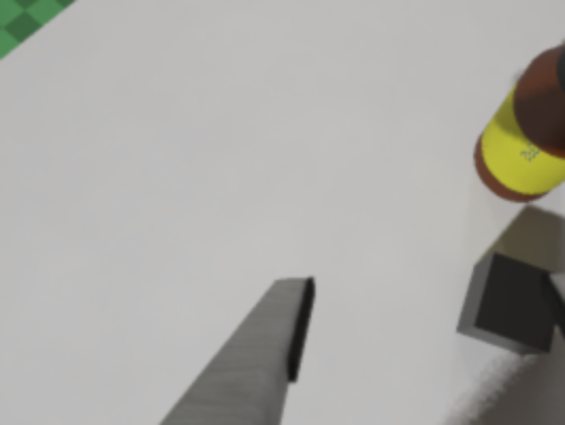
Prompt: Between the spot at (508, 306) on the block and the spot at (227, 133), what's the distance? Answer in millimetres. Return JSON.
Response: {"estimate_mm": 145}

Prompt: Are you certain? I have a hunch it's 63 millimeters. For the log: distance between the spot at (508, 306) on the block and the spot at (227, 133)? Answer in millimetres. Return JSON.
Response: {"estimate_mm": 145}

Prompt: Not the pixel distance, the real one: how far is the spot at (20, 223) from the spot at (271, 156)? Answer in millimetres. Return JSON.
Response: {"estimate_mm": 107}

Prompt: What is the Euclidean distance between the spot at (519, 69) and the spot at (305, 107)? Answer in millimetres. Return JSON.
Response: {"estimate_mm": 108}

